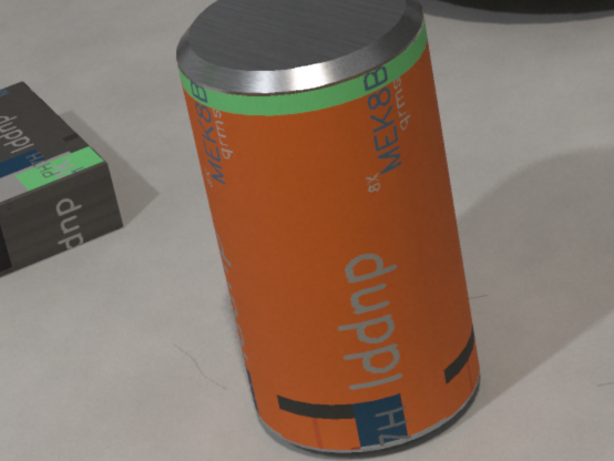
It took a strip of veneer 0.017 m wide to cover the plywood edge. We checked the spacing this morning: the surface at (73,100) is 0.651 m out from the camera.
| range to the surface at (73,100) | 0.651 m. |
